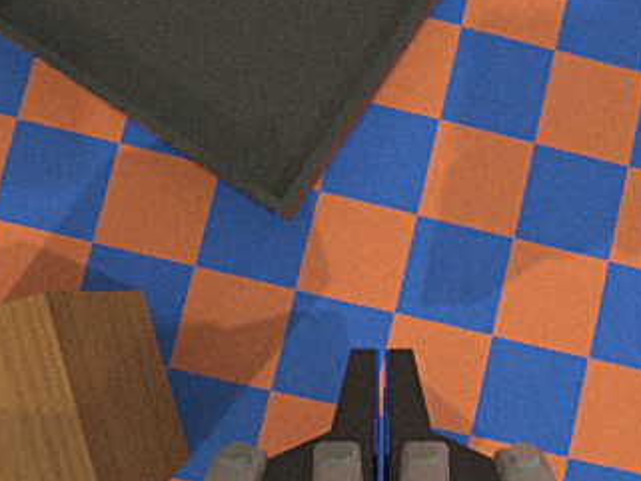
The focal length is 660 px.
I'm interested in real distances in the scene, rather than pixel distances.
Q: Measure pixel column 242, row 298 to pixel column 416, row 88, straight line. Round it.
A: 7 centimetres.
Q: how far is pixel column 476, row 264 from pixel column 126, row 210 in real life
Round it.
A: 9 centimetres.
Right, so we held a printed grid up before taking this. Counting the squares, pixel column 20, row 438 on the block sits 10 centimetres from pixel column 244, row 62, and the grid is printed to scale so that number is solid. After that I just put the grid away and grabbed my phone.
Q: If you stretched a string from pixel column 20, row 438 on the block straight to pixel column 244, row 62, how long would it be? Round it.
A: 10 centimetres.
